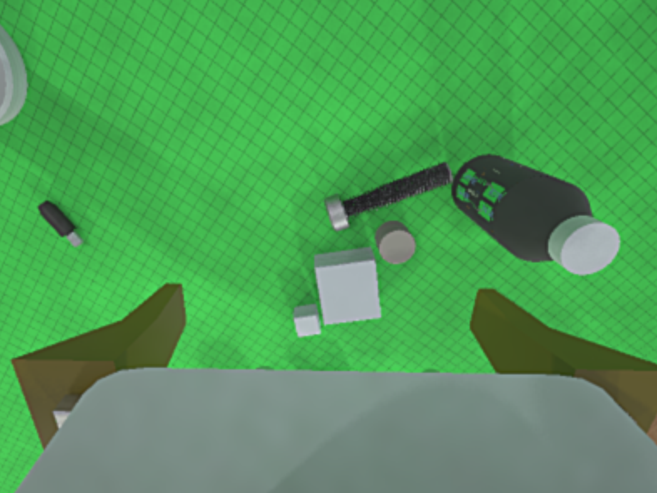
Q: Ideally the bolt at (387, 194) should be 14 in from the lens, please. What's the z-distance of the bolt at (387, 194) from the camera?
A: It's 13.4 in away.
